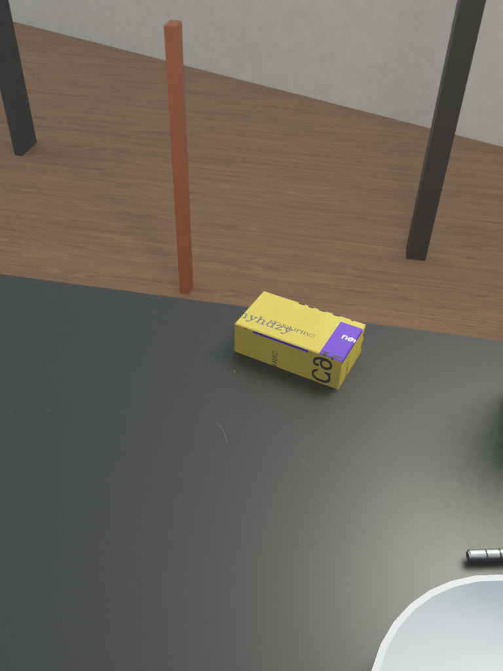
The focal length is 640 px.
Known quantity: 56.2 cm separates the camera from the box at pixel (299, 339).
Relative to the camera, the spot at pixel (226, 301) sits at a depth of 262.2 cm.
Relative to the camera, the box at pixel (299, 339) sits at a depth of 56.2 cm.
